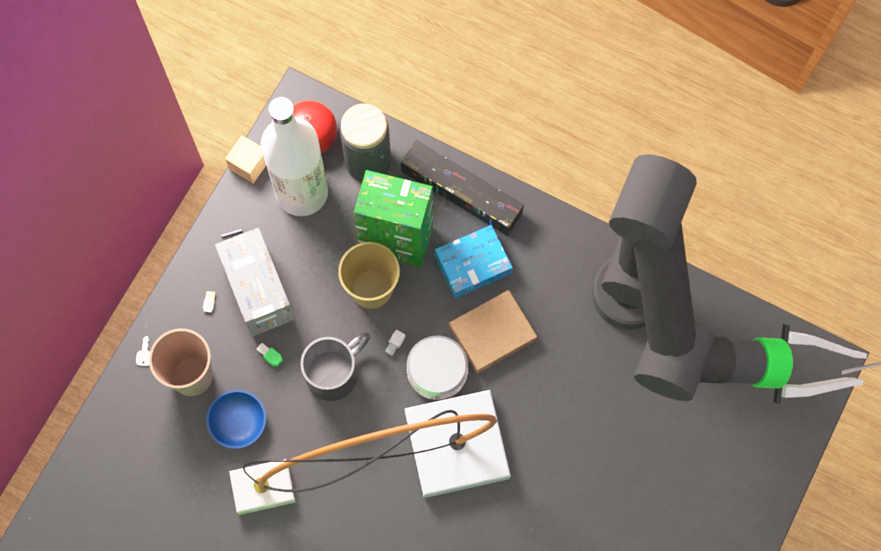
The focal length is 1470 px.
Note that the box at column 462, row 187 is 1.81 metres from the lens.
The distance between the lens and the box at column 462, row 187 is 1.81 metres.
